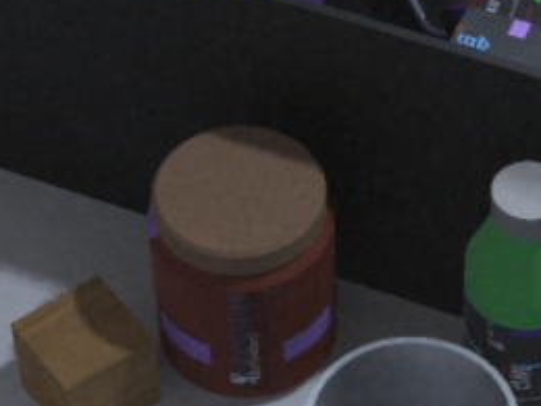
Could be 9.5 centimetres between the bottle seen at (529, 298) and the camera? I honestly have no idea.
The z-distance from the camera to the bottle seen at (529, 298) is 104.9 centimetres.
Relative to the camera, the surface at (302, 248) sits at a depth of 109 centimetres.
